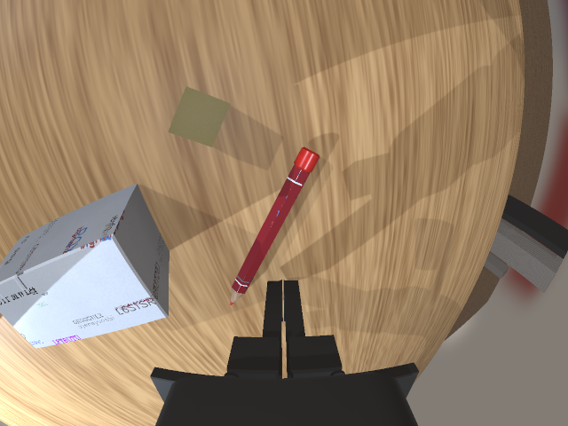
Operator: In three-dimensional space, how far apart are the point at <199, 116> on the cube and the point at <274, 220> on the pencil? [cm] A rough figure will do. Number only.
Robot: 6
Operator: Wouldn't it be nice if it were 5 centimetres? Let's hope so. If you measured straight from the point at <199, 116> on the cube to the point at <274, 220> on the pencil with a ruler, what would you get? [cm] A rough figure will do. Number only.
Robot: 6
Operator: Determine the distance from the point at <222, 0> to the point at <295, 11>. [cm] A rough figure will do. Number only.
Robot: 3
